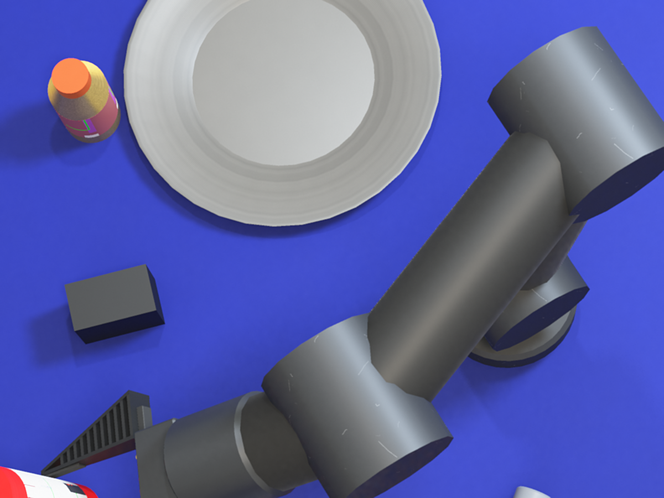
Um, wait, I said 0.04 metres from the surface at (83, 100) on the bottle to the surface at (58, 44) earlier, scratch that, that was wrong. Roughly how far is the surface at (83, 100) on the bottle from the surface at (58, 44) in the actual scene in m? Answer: Approximately 0.12 metres.
